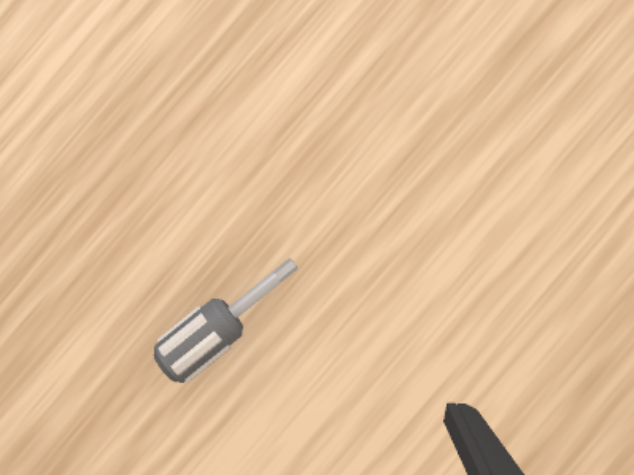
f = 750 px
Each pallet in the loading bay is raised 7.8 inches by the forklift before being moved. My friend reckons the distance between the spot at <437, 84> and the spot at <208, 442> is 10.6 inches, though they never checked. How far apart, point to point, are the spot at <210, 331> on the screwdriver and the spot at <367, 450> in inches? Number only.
3.6
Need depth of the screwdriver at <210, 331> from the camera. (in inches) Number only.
13.2
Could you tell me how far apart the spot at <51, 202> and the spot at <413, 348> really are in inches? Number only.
7.3
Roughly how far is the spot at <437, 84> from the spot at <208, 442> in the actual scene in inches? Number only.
7.9
